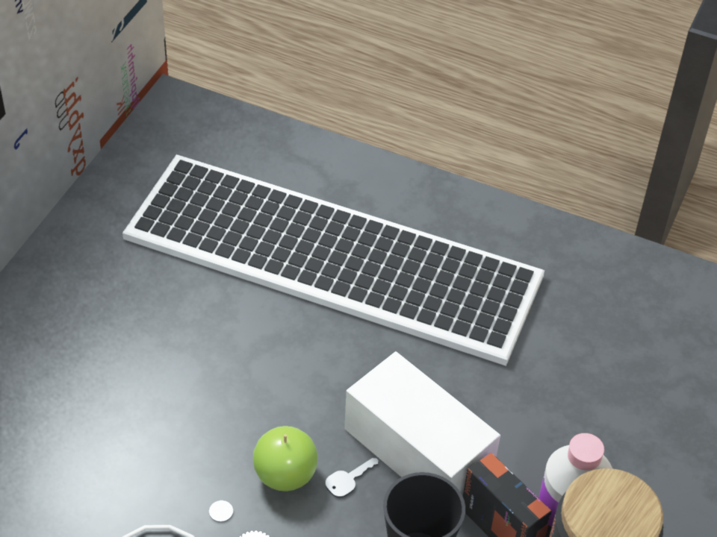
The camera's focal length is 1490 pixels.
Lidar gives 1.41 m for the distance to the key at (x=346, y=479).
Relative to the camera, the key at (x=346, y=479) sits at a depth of 1.41 m.
